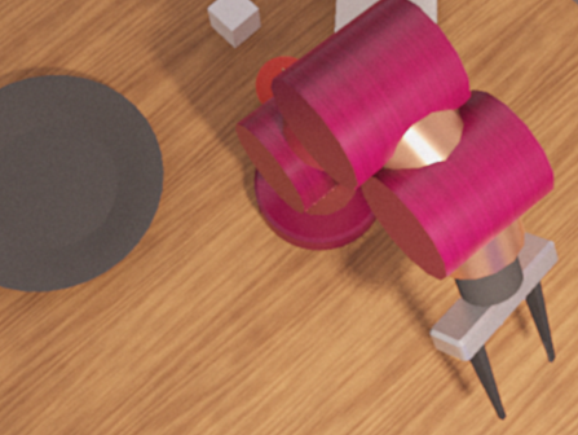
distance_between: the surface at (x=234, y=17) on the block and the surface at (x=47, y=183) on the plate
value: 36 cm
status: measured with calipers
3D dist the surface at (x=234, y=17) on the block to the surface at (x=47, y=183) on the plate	36 cm
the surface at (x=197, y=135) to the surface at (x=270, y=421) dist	43.2 cm
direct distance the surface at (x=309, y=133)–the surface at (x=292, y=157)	22.2 cm
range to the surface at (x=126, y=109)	174.4 cm
